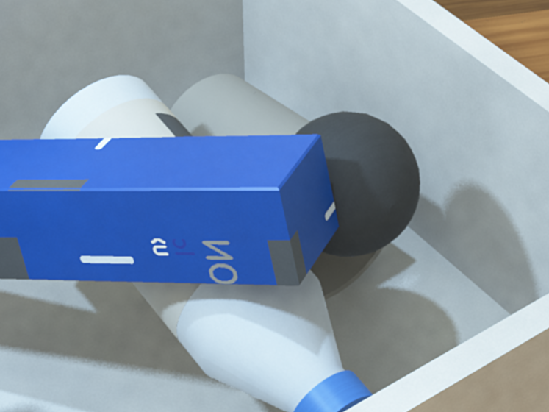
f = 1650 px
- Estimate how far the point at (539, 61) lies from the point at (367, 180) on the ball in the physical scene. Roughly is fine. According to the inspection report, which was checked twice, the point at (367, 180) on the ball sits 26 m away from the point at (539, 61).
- 26 m can't be right. It looks like about 26 centimeters.
